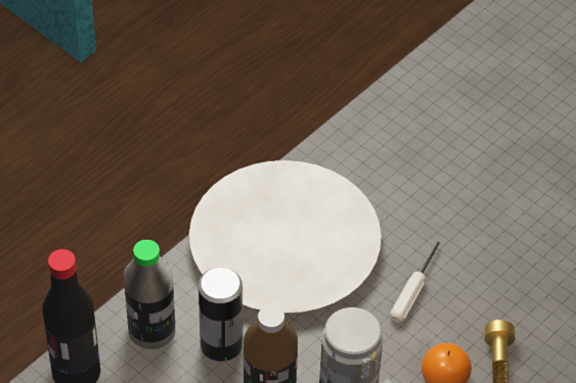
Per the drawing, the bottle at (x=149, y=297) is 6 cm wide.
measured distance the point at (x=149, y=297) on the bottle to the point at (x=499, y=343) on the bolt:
45 cm
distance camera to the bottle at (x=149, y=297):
233 cm
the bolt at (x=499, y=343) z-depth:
240 cm
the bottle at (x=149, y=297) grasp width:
6 cm
